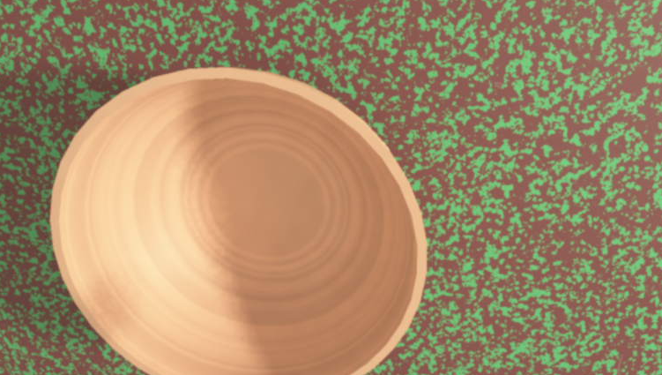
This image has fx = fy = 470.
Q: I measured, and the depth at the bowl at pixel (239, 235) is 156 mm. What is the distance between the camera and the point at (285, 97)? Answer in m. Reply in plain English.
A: That's 0.123m.
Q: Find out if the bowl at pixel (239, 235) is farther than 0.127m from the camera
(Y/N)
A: Y
